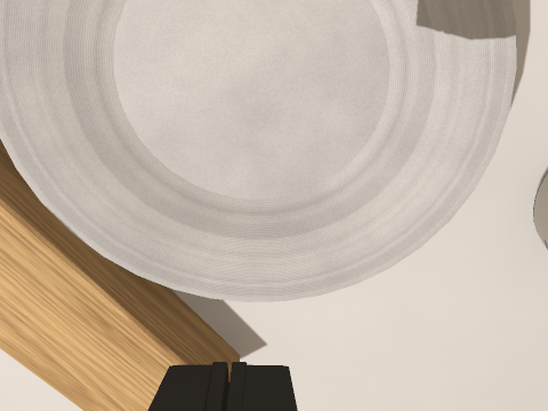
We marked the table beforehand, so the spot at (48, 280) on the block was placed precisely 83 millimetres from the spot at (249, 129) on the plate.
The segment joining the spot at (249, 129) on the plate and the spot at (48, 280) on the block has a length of 83 millimetres.
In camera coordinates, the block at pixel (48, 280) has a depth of 191 millimetres.
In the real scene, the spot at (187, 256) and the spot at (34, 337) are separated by 62 millimetres, point to point.
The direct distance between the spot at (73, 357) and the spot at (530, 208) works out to 175 millimetres.
